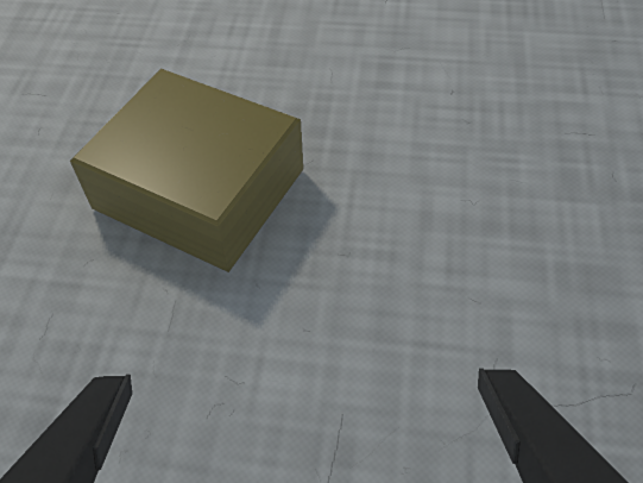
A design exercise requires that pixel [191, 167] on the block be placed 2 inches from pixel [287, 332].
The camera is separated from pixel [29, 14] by 14 inches.
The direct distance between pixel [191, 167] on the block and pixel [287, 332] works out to 3 inches.
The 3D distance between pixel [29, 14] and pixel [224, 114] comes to 6 inches.
